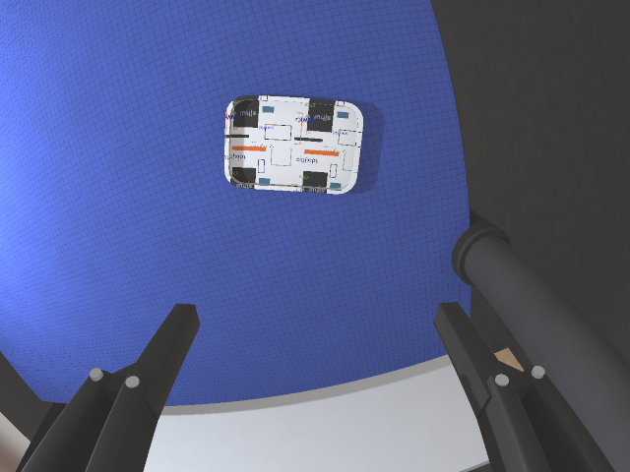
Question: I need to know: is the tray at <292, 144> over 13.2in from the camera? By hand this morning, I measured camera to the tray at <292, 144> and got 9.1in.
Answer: No

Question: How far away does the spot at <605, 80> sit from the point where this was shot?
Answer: 24.7in

